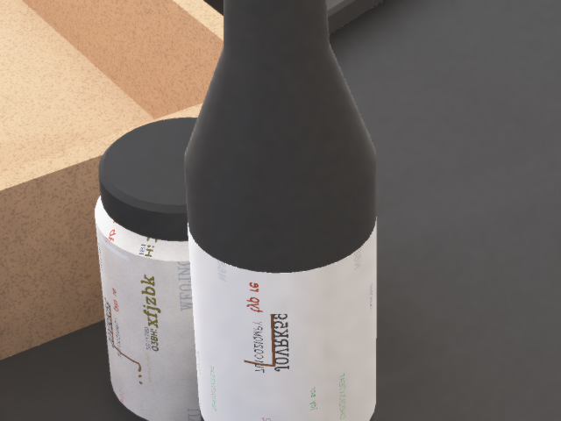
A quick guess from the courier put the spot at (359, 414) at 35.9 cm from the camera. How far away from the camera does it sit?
65 cm
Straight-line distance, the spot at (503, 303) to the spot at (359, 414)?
14.3 cm
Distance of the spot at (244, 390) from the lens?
63.2 cm
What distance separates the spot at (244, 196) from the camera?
59 cm
